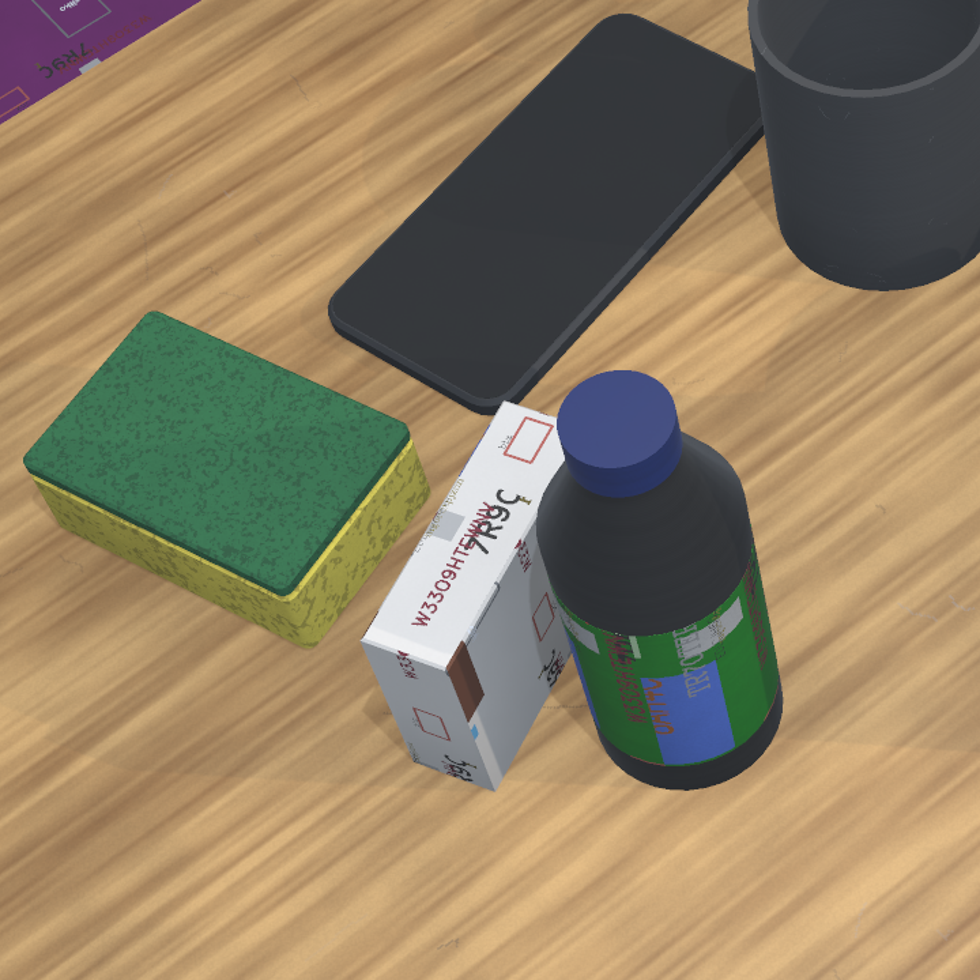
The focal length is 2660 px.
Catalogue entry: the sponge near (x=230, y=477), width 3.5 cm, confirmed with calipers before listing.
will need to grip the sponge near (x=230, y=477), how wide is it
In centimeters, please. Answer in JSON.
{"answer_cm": 3.5}

